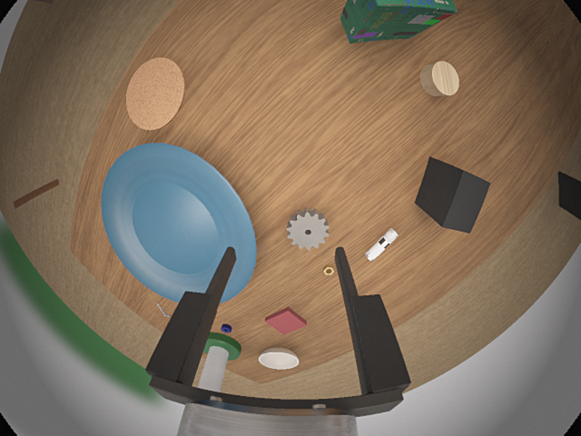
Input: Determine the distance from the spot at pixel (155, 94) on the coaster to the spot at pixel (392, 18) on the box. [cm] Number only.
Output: 25.5
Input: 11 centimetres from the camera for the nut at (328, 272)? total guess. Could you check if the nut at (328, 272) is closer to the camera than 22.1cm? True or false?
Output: False.
